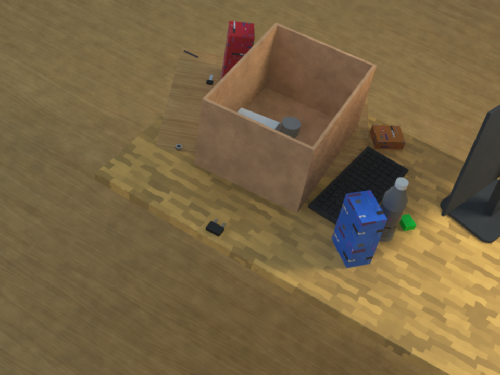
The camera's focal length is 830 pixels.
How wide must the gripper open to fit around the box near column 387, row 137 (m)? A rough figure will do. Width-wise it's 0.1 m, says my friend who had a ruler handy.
0.1 m
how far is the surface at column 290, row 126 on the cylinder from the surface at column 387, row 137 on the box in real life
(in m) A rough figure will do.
0.3 m
